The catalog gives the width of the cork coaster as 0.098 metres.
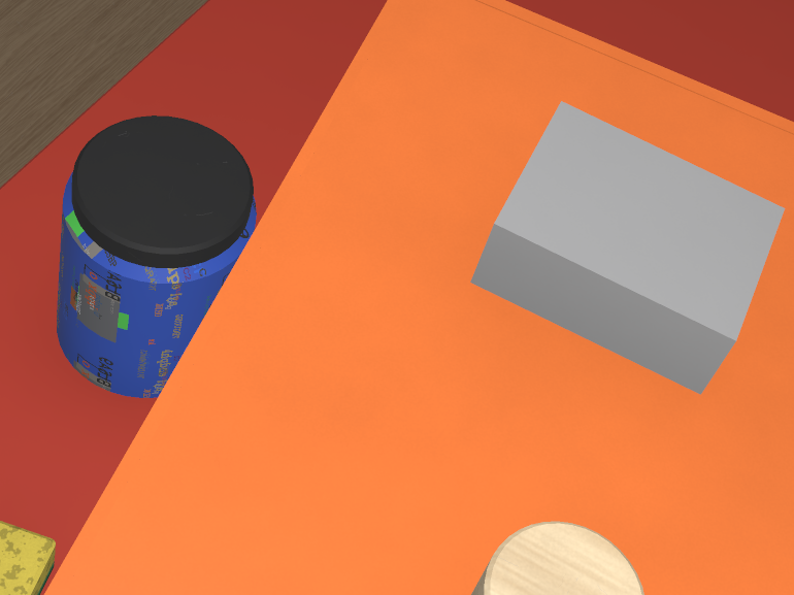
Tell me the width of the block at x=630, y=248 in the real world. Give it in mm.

The block at x=630, y=248: about 76 mm.

